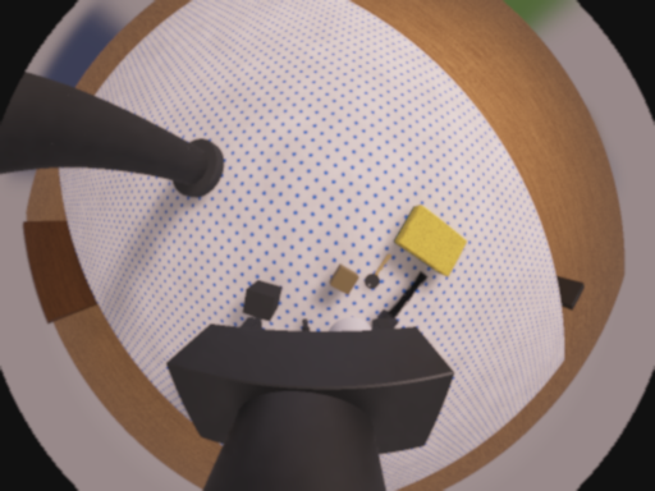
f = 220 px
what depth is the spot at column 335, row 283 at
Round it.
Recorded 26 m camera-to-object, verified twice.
About 26 cm, going by the photo. Is 26 m a typo?
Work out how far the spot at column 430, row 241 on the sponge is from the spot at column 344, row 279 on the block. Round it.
~12 cm
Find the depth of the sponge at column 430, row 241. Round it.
~26 cm
